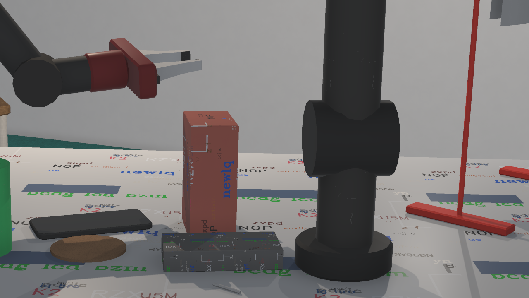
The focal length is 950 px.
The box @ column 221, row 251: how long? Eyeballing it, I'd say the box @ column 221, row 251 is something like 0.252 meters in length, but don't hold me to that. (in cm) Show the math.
Depth ≈ 114.2 cm
Opposite edges: (161, 252), (283, 250)
Size in the image = √((283 - 161)² + (252 - 250)²) = 122 px
Physical size = depth · size in the image / focal length = 114.2 · 122 / 950 = 14.7 cm
